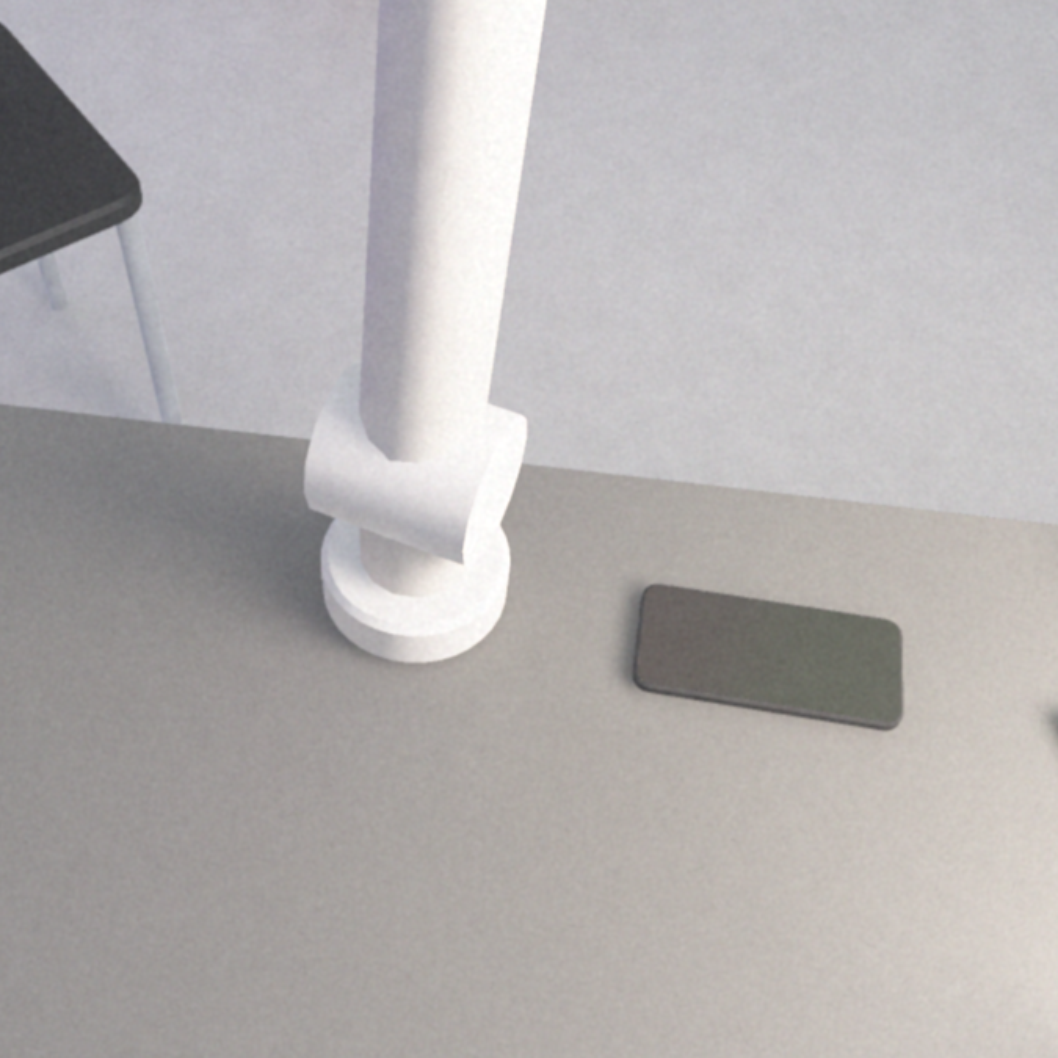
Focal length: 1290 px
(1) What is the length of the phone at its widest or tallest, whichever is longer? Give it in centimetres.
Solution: Approximately 14.3 cm.
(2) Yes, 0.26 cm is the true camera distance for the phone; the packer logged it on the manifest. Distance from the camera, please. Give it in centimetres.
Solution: Roughly 69.7 cm. The 0.26 cm figure must have the wrong number or unit.
